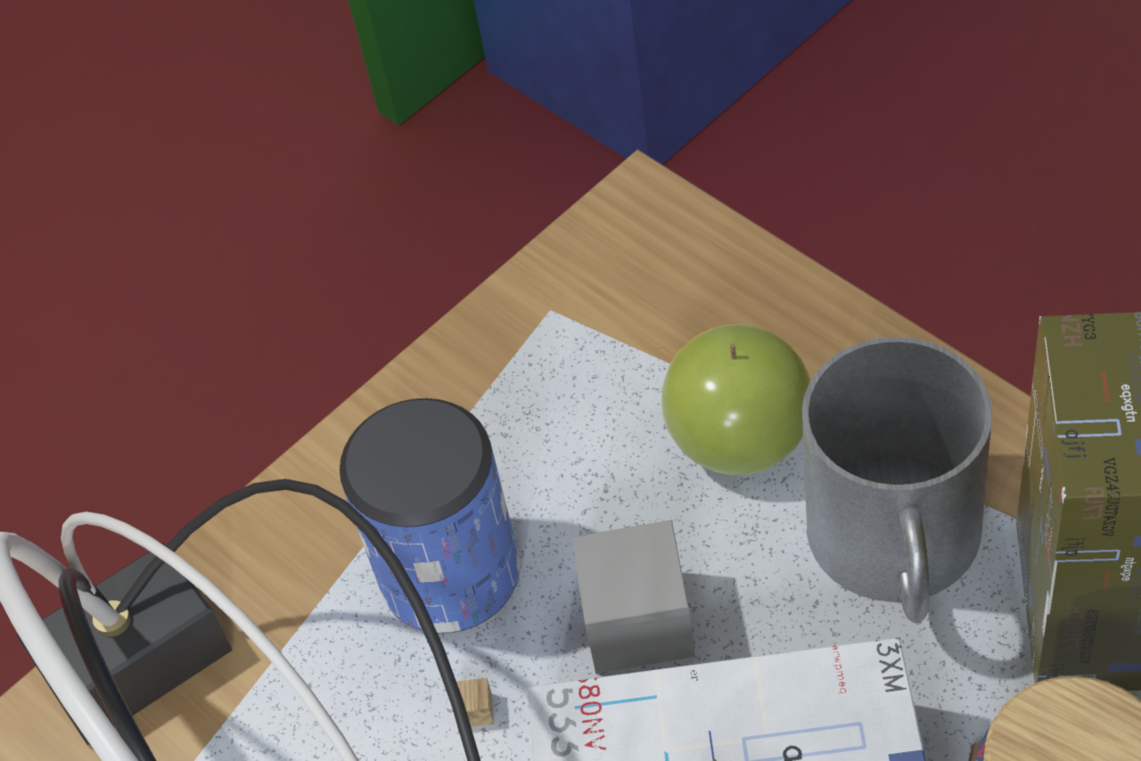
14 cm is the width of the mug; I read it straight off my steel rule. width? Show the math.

Actual size = 14.0 cm, as given
There's nothing to calculate: the width is 14.0 cm.
